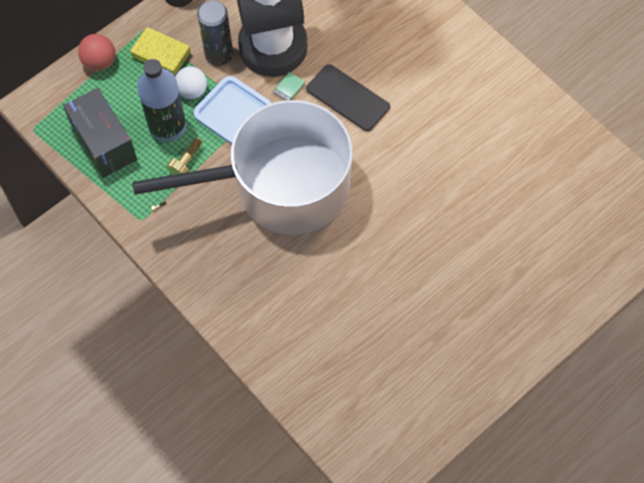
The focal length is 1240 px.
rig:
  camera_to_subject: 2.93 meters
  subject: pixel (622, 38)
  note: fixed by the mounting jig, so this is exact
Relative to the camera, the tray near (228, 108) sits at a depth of 1.96 meters.
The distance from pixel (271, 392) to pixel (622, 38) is 1.57 meters.
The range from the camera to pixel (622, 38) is 2.93 meters.
